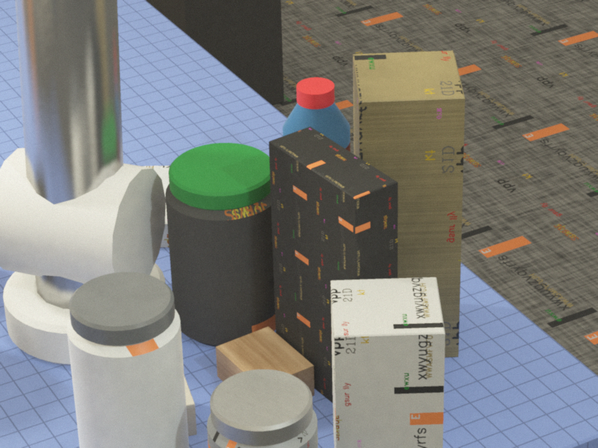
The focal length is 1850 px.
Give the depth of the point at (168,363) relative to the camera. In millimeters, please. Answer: ~1156 mm
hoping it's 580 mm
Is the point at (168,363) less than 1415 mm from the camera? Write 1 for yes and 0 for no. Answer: 1
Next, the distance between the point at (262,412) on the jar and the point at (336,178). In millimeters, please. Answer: ~169 mm
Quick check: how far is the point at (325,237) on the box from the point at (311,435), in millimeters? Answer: ~150 mm
